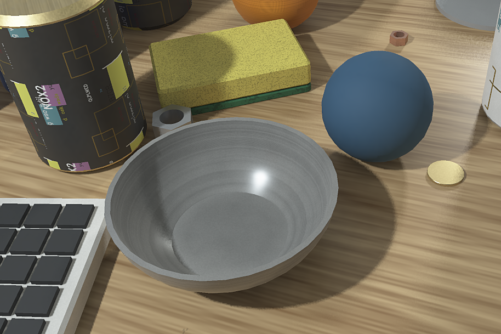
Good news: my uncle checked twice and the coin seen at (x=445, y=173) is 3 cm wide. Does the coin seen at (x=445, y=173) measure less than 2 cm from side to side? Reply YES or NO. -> NO
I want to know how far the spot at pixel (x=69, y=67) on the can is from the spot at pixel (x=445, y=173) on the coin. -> Straight line: 31 cm.
